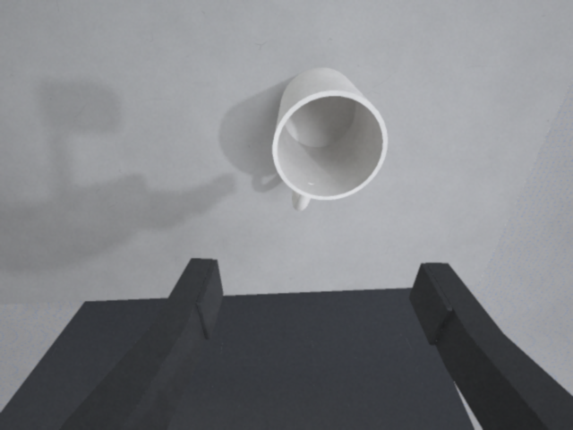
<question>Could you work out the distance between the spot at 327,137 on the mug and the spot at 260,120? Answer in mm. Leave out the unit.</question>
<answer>71</answer>
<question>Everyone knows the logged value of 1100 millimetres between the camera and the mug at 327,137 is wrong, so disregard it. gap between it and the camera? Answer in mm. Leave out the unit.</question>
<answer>285</answer>
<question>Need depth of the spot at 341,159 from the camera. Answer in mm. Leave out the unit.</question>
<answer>251</answer>
